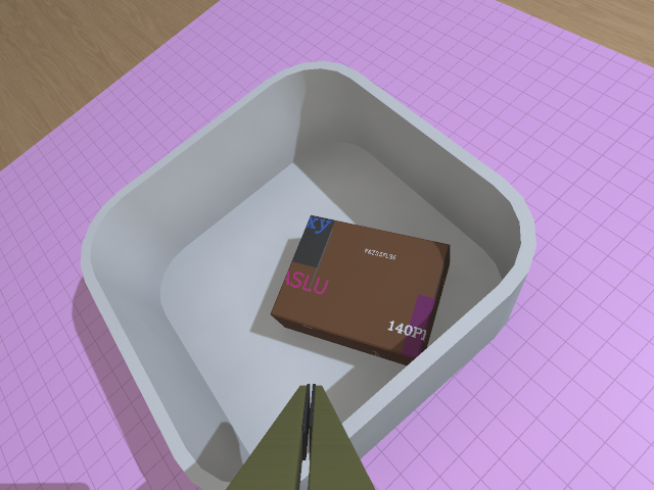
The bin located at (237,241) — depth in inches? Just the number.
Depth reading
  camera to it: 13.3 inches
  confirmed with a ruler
13.3
